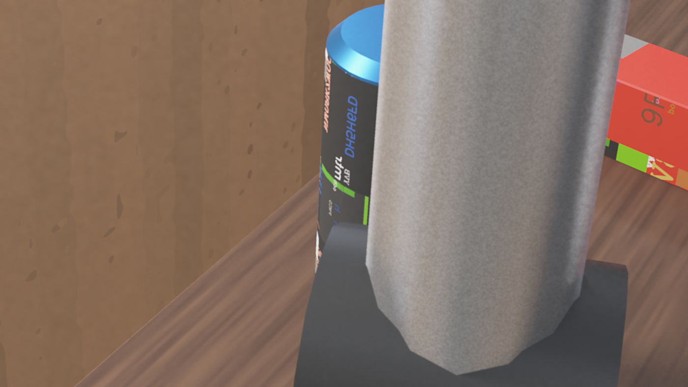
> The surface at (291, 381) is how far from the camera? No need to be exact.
48 cm
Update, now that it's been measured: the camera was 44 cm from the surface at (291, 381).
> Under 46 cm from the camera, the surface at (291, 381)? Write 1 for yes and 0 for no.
1
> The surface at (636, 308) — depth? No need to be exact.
48 cm
